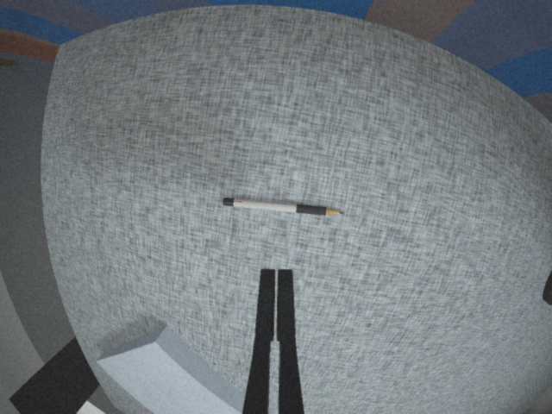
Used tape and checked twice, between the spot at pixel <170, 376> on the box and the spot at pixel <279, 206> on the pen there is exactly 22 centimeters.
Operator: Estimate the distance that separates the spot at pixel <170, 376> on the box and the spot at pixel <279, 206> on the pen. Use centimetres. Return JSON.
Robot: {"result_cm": 22}
